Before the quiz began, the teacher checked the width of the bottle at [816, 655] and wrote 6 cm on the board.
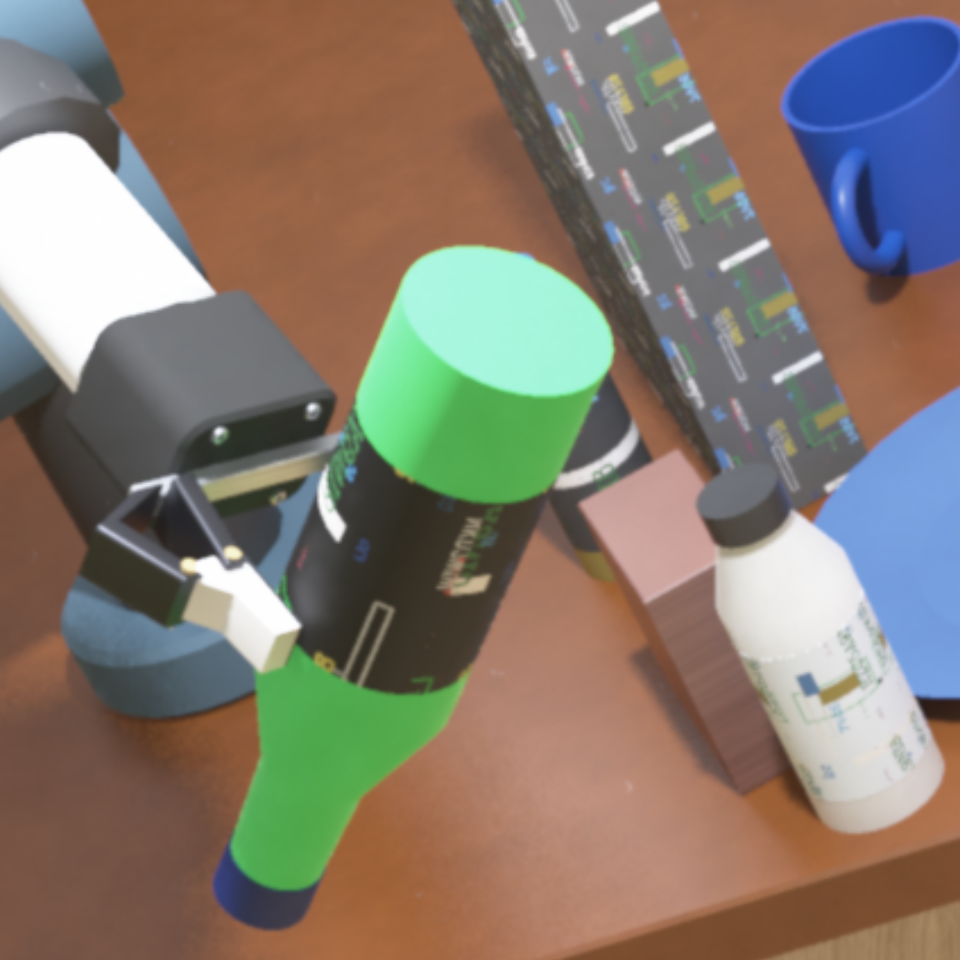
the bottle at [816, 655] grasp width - 6 cm
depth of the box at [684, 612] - 198 cm
